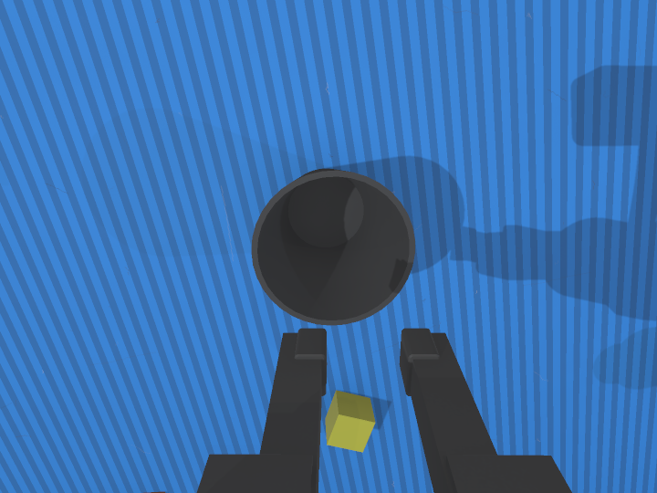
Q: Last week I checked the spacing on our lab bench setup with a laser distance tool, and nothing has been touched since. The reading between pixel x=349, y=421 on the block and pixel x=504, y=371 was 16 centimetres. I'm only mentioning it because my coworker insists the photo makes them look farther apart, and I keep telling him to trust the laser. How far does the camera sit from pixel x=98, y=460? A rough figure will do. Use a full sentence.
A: Seen from the camera, pixel x=98, y=460 lies at a depth of 43 centimetres.
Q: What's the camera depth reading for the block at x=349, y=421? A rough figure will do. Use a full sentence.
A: Relative to the camera, the block at x=349, y=421 sits at a depth of 39 centimetres.
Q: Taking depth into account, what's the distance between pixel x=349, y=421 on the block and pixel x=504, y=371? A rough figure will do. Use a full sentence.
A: Taking depth into account, pixel x=349, y=421 on the block and pixel x=504, y=371 are 16 centimetres apart.
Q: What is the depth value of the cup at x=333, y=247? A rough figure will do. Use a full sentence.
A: Measured from the camera, the cup at x=333, y=247 is 37 centimetres away.
